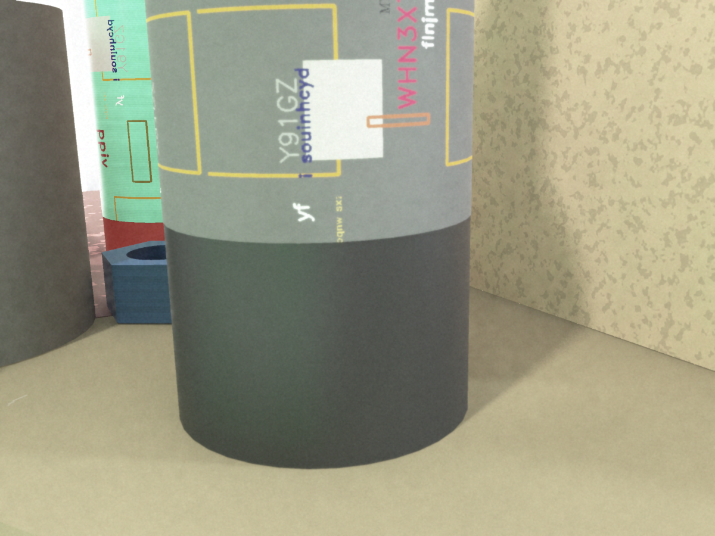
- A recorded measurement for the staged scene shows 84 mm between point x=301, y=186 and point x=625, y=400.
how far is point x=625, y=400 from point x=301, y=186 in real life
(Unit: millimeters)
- 84 mm
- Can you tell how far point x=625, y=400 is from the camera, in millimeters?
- 156 mm
